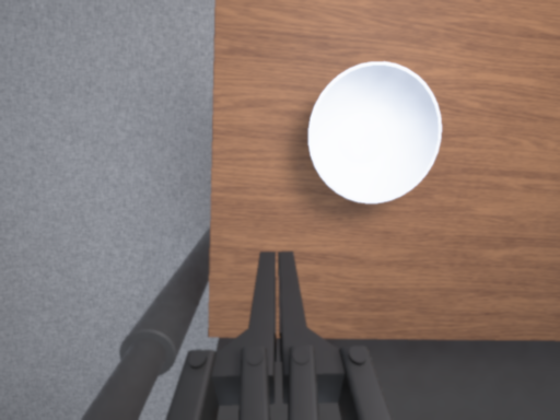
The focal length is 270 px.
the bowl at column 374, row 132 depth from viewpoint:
41 centimeters.
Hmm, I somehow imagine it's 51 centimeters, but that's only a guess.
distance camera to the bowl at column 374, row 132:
41 centimeters.
